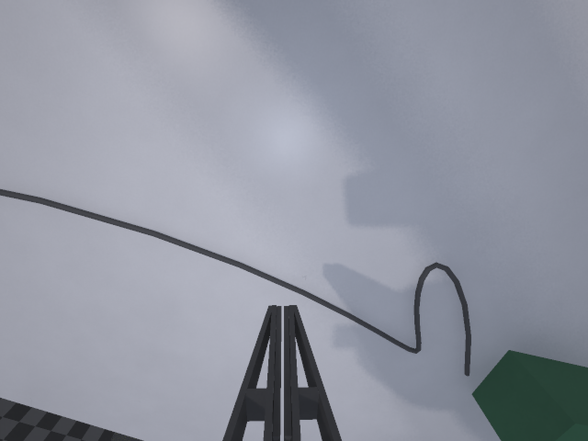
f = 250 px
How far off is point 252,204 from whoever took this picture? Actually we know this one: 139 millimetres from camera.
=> 139 millimetres
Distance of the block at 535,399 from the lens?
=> Approx. 159 millimetres
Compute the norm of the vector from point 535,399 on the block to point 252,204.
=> Approx. 212 millimetres
